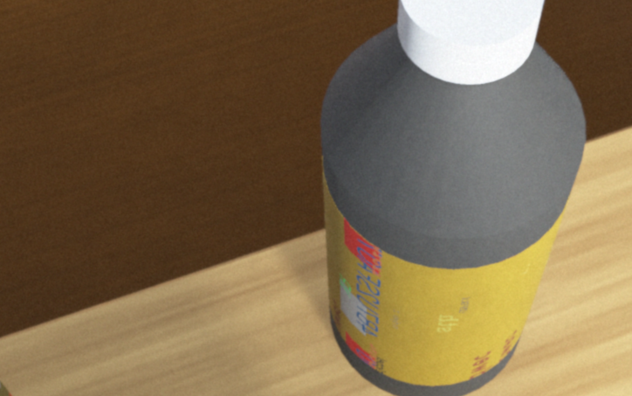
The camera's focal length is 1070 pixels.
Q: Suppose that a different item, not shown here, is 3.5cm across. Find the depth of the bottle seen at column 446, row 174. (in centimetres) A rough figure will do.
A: 24
